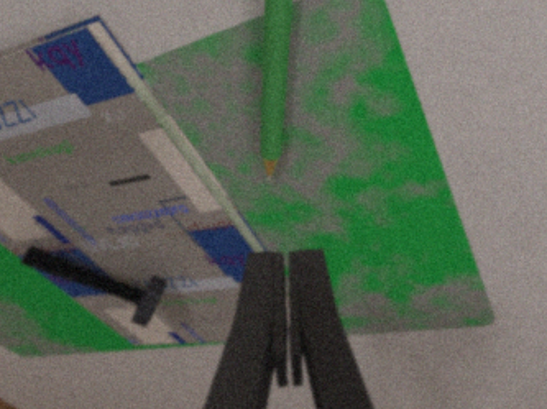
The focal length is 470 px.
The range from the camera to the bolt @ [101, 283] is 274 mm.
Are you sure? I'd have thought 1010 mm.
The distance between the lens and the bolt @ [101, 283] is 274 mm.
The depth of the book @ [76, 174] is 231 mm.
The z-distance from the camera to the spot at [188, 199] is 228 mm.
